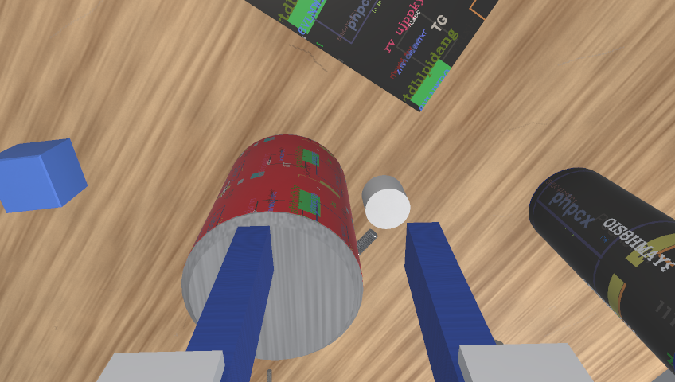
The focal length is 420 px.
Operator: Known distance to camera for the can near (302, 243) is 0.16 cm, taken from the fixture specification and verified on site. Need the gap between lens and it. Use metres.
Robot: About 0.159 meters, going by the photo. Is 0.16 cm a typo?
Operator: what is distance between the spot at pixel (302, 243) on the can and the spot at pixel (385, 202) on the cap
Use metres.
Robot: Approx. 0.103 meters
